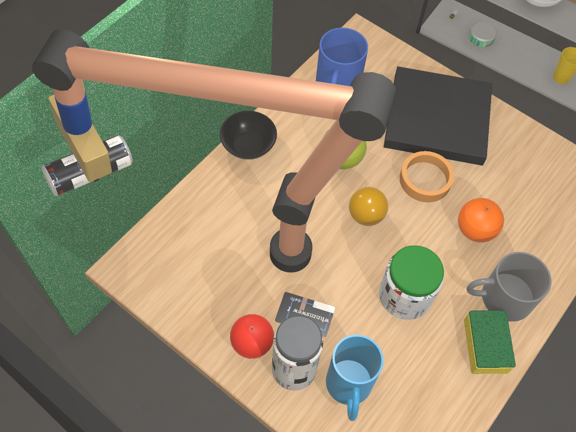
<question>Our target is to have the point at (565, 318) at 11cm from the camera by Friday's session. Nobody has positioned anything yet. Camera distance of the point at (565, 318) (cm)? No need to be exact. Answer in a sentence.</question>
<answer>The depth at the point at (565, 318) is 192cm.</answer>
